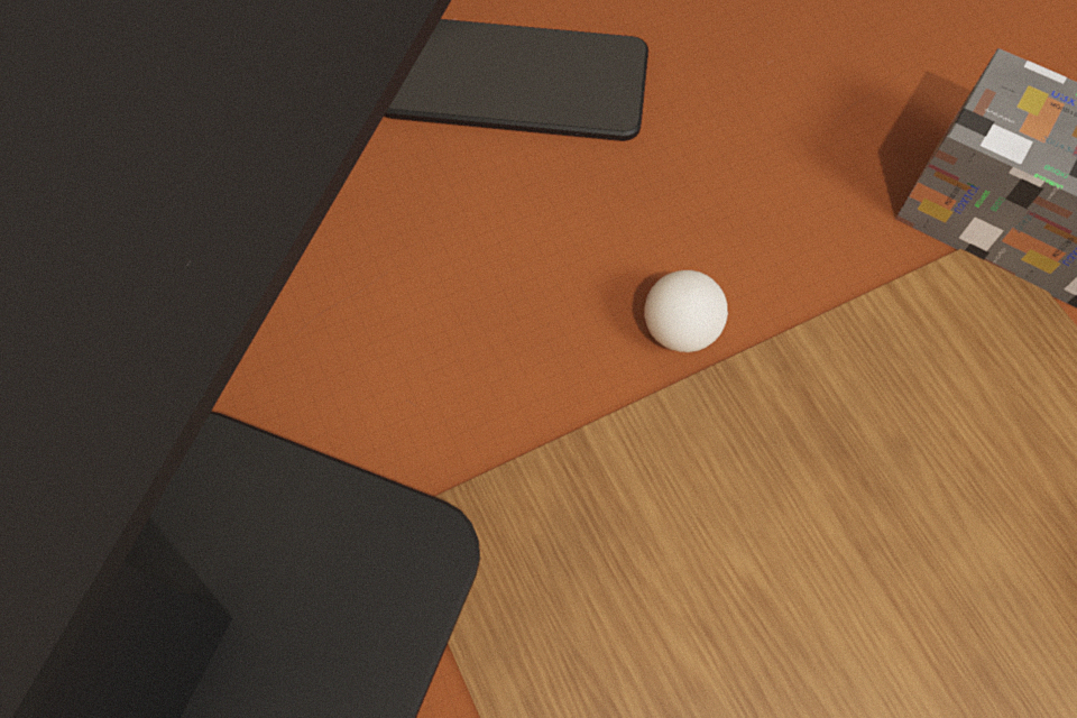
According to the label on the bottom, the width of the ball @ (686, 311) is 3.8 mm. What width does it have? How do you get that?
3.8 mm can't be right, so I'll go by the picture.
Distance from the camera ≈ 43.9 cm
Opposite edges: (645, 311), (726, 311)
Size in the image = 726 - 645 = 81 px
Focal length ≈ 910 px
Actual size = distance from the camera * size in the image / focal length = 43.9 * 81 / 910 = 3.9 cm
